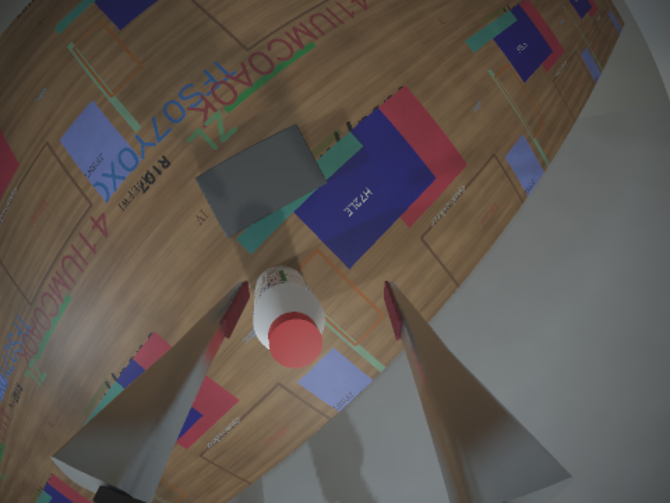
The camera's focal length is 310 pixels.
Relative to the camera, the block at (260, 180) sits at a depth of 0.224 m.
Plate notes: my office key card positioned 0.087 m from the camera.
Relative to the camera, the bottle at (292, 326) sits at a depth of 0.16 m.
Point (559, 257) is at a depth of 0.559 m.
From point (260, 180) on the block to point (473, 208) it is 0.232 m.
